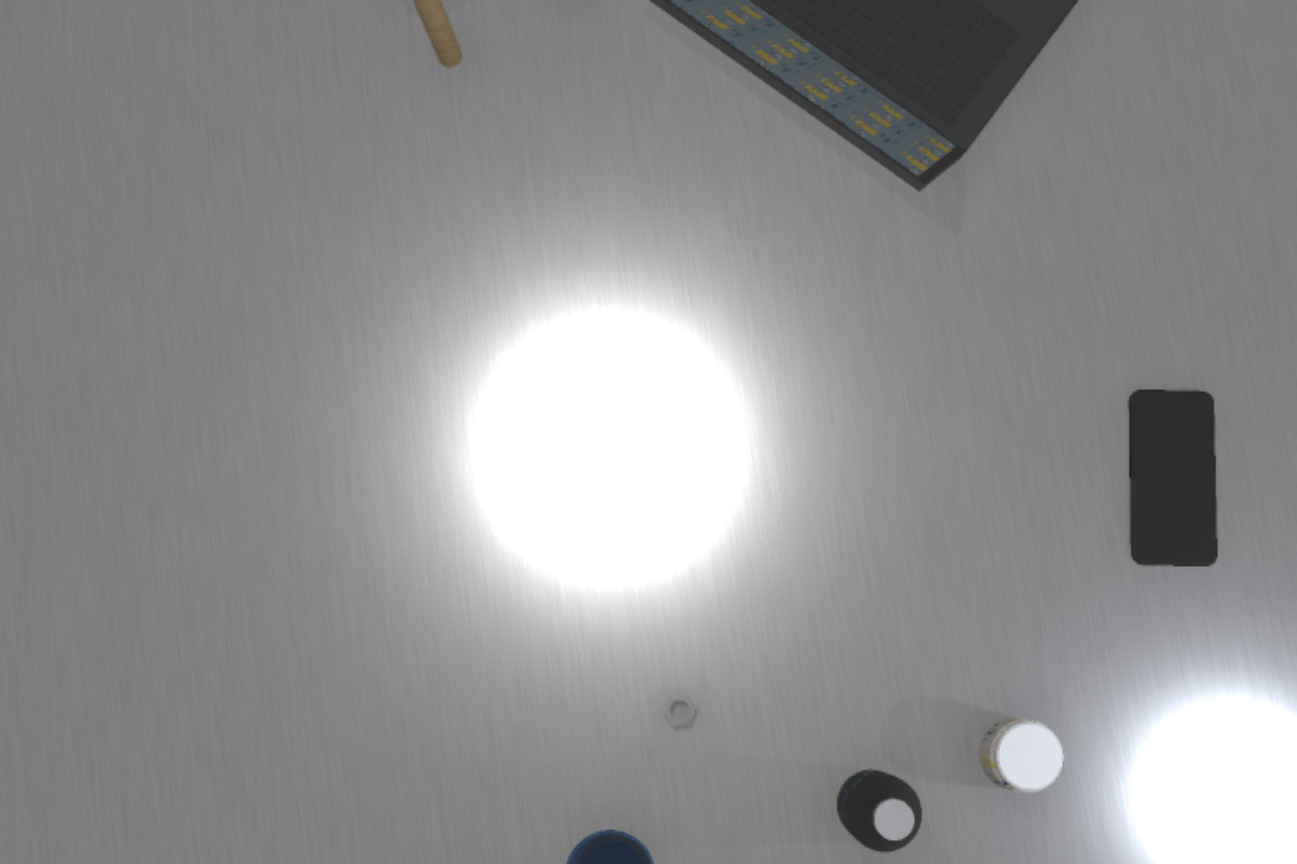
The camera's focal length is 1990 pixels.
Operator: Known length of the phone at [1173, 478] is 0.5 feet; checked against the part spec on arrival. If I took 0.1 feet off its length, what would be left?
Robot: 0.4 feet
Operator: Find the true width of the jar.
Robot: 0.2 feet
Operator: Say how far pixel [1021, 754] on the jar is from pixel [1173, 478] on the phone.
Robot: 1 foot
